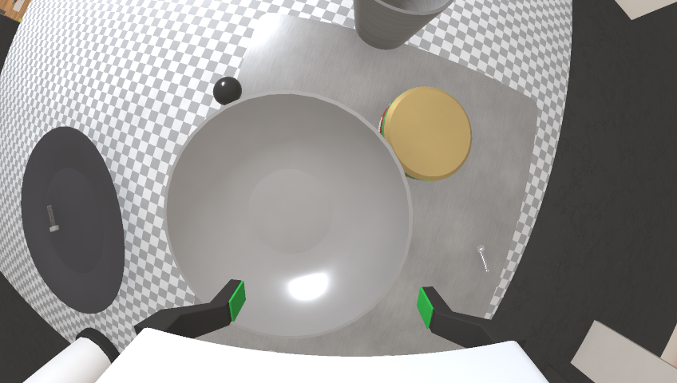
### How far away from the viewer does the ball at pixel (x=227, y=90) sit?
Roughly 22.5cm

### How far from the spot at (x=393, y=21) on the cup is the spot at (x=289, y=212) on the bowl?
Roughly 18.8cm

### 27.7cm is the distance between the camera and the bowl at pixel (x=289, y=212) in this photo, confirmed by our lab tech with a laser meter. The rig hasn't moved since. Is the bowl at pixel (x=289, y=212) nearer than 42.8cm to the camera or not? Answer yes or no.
Yes

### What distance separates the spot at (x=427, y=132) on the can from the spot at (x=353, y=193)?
Roughly 9.1cm

